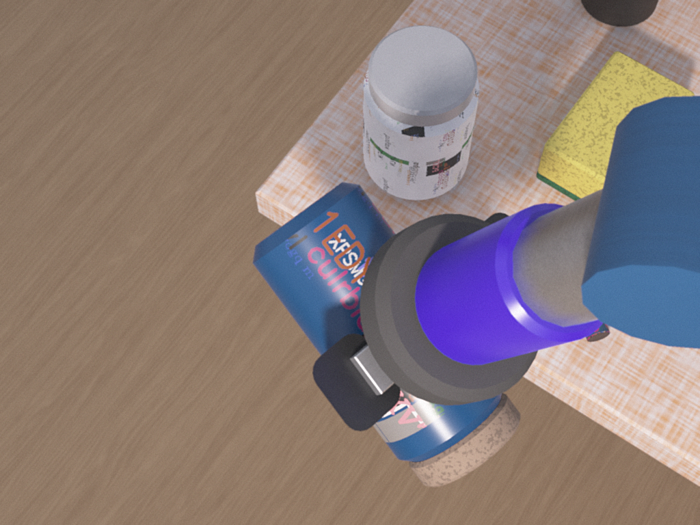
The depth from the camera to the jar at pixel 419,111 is 24.6 inches.
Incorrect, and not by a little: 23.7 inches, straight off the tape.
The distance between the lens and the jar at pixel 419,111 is 23.7 inches.
